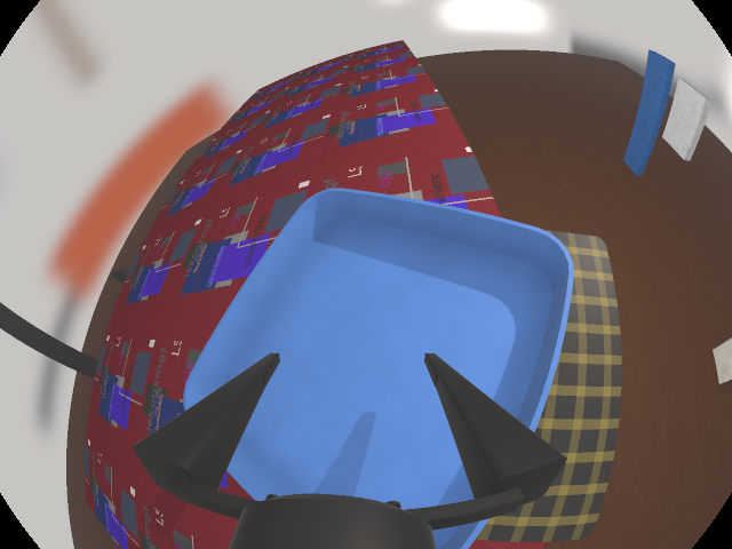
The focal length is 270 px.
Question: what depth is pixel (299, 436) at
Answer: Roughly 21.6 centimeters.

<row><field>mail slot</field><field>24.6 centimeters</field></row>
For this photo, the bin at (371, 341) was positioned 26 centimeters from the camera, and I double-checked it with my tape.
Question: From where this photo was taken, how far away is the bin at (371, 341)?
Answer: 26 centimeters.

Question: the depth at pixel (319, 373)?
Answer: Roughly 25.7 centimeters.

